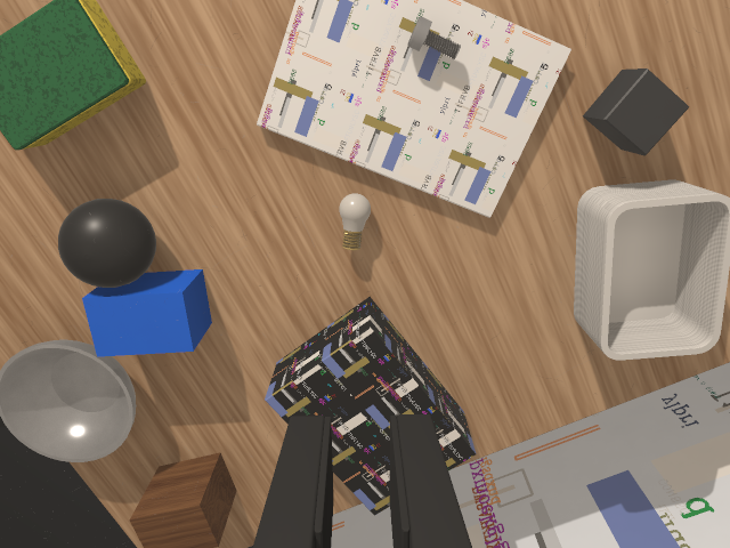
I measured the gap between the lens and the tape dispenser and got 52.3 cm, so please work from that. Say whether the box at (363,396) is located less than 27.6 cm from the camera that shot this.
no

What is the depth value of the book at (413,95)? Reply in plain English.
The book at (413,95) sits 36.5 cm from the camera.

